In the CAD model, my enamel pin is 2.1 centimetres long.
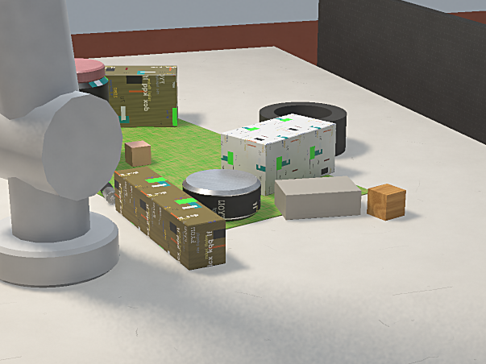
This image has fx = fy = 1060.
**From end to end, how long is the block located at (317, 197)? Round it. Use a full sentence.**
The true length of the block located at (317, 197), not its pixel size, is 9 centimetres.

